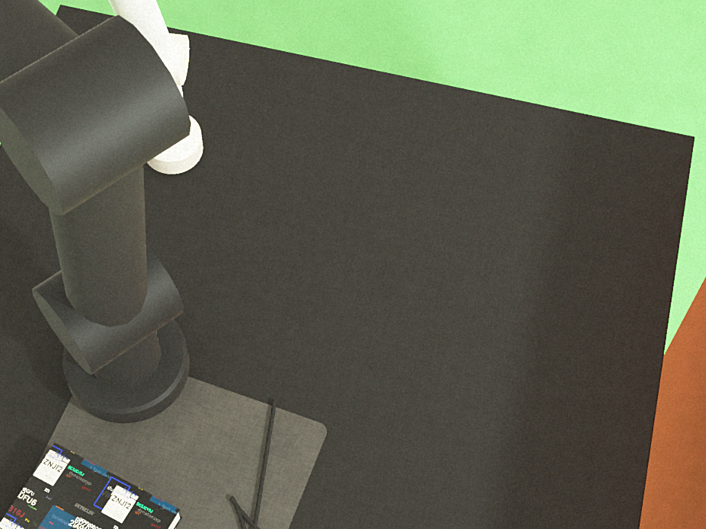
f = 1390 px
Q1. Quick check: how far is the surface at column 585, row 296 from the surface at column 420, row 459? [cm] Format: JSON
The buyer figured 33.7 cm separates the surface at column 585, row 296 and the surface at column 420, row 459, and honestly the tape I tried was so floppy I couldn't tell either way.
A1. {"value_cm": 27.5}

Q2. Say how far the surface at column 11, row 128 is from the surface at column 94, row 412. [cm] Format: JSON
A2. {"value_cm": 58.9}

